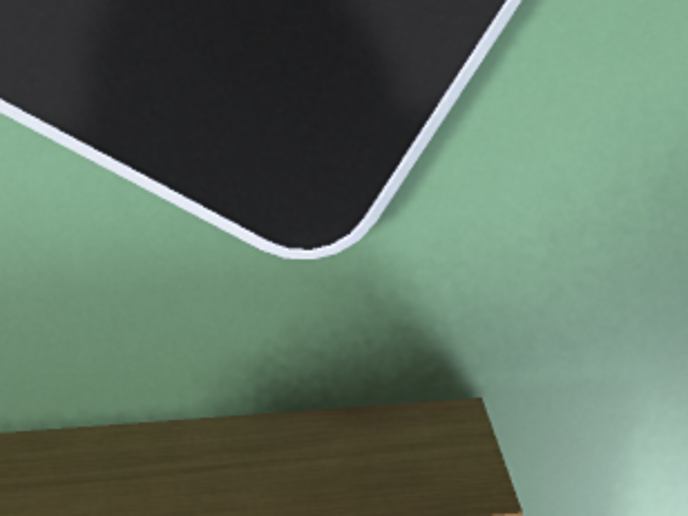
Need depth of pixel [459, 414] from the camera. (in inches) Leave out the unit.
6.2
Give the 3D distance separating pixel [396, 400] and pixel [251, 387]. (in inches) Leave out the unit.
0.8
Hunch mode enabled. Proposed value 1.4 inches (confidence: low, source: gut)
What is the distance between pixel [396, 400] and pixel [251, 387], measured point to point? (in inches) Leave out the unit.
0.8
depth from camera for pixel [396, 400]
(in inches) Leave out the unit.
6.3
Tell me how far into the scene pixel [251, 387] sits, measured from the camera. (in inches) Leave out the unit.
6.2
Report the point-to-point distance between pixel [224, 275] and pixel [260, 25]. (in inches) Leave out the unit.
1.4
